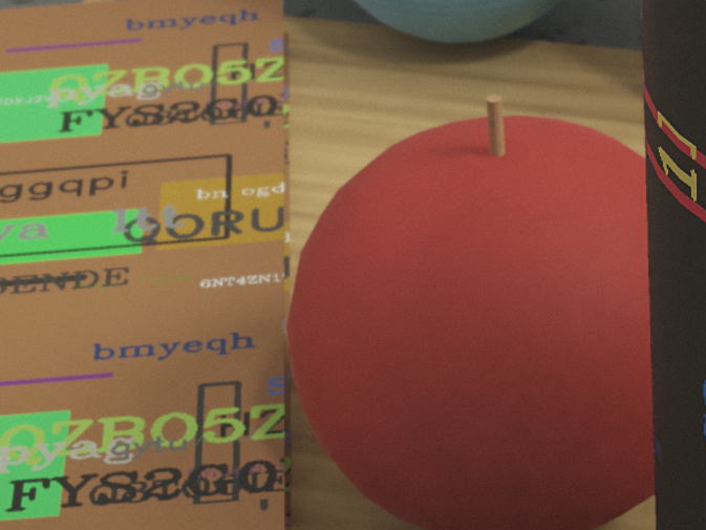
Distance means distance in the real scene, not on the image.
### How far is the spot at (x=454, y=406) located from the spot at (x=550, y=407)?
around 15 mm

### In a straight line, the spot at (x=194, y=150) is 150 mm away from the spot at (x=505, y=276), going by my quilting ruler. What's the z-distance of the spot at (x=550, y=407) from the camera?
around 427 mm

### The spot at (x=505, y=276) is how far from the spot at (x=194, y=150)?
150 mm

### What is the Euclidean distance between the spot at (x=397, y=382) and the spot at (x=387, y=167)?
around 39 mm

